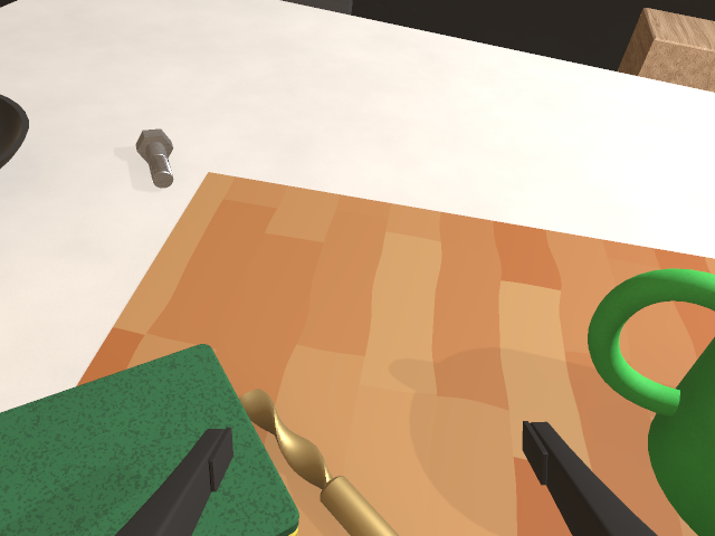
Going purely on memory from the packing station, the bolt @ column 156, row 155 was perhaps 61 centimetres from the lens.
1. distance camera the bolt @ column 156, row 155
29.6 centimetres
